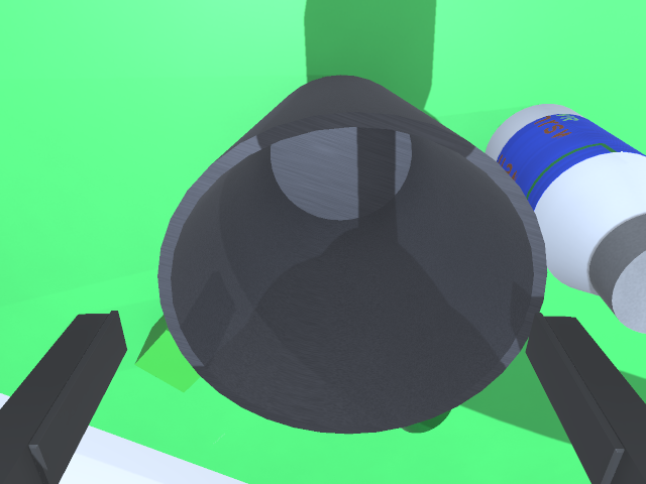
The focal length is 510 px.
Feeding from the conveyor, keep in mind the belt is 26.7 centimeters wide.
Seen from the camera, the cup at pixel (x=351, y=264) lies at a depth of 19.8 centimeters.
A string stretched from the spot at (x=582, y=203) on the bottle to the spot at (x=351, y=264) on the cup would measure 8.4 centimeters.
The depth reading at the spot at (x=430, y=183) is 18.7 centimeters.
